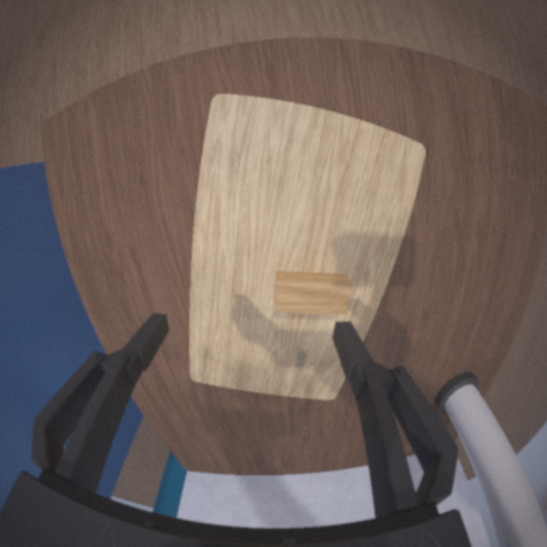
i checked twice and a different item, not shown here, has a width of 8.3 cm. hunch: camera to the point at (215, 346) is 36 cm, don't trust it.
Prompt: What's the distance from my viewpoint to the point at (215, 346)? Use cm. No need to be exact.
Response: 30 cm

